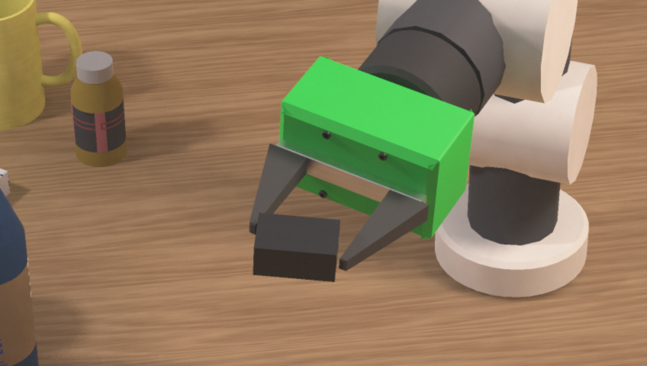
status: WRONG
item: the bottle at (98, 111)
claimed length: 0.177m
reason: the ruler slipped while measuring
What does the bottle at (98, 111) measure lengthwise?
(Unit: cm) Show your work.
Depth ≈ 182.2 cm
Endpoints: (93, 51), (102, 166)
Span in the image = √((102 − 93)² + (166 − 51)²) = 115 px
Focal length ≈ 2180 px
Actual span = depth × span in the image ÷ focal length = 182.2 × 115 ÷ 2180 = 9.6 cm
